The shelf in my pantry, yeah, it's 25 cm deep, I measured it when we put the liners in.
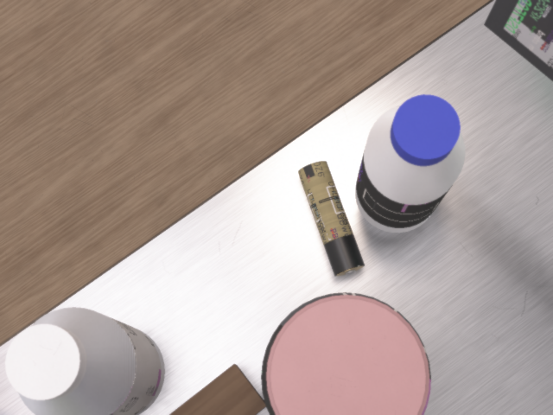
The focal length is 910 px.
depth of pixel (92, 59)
140.8 cm
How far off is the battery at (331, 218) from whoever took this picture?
51.5 cm
